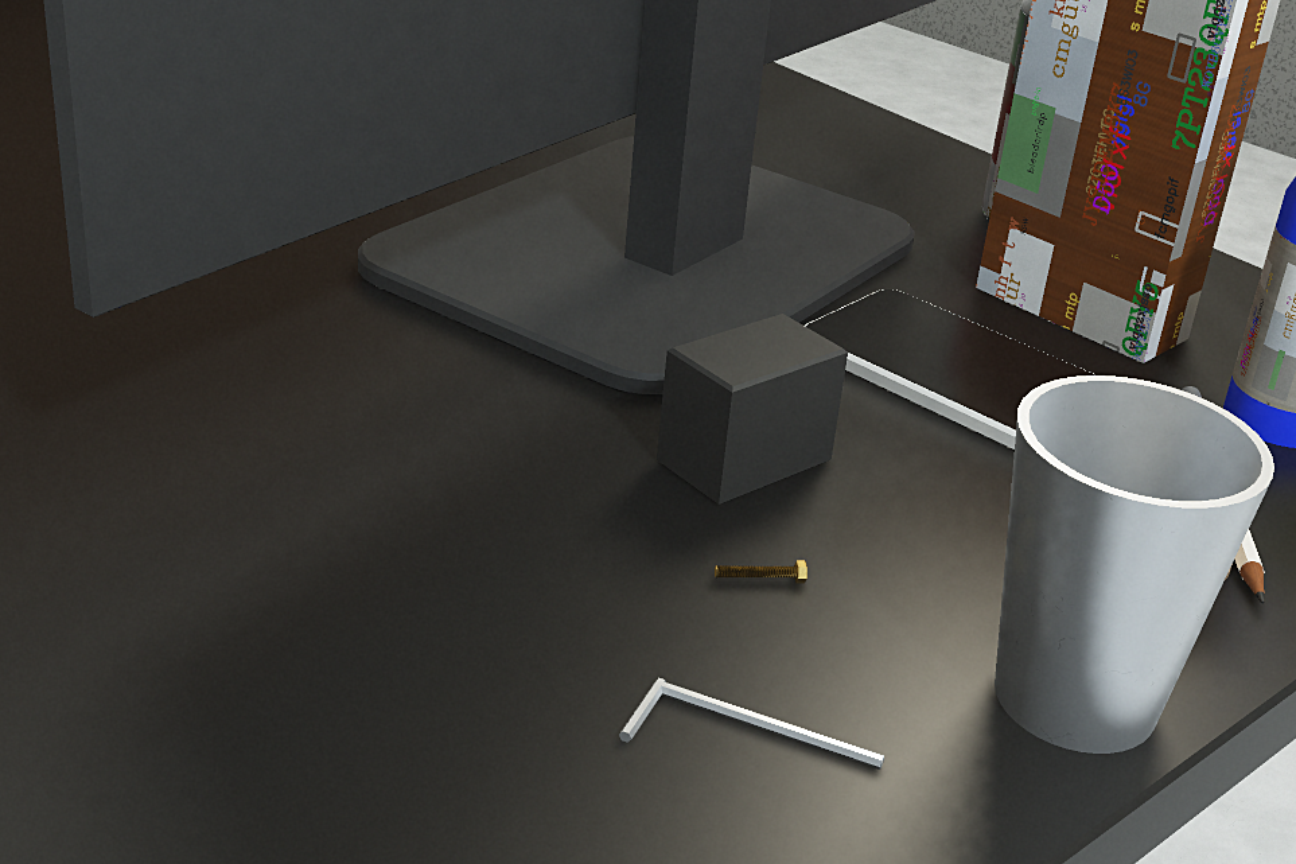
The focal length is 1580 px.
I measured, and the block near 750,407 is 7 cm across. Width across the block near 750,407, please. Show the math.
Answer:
Real size ≈ 7.0 cm (your figure)
No estimate is needed, so the answer is 7.0 cm.
